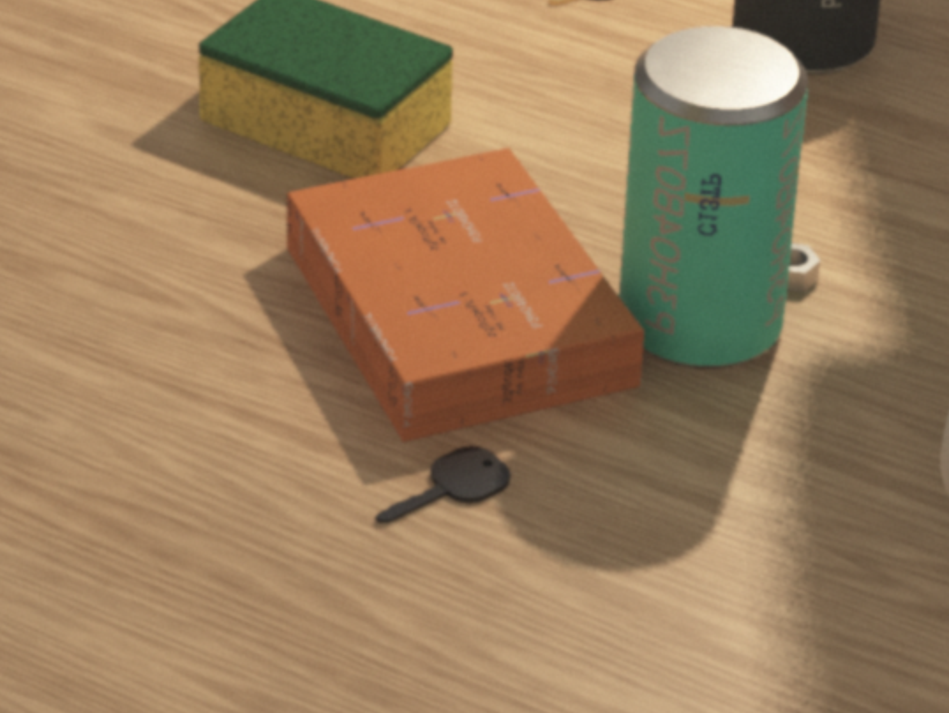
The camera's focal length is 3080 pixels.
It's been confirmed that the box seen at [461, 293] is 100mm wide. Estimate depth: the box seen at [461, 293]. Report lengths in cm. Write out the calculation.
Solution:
Actual size ≈ 10.0 cm (from the question)
Opposite edges: (331, 321), (592, 259)
Size in the image = √((592 - 331)² + (321 - 259)²) = 268 px
Depth = focal length × actual size / size in the image = 3080 × 10.0 / 268 = 114.9 cm
